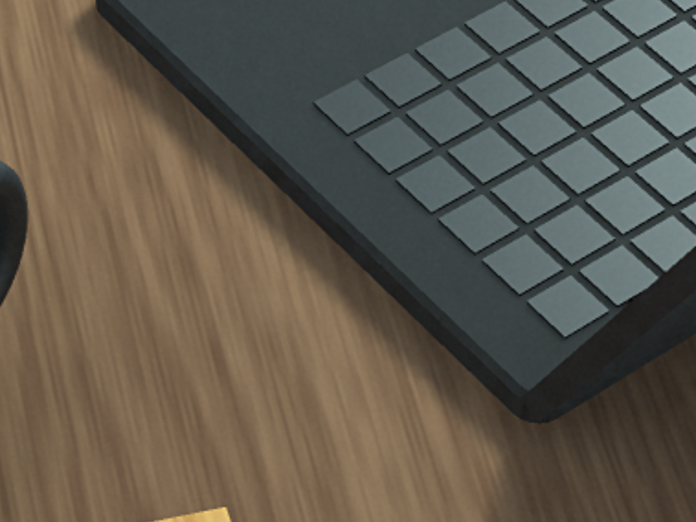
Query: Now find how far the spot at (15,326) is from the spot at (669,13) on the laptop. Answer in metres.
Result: 0.222 metres
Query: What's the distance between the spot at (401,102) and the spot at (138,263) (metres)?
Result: 0.092 metres
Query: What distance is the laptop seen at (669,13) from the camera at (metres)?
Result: 0.903 metres
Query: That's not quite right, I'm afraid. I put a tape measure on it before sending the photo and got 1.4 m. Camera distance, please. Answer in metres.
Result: 1.4 metres
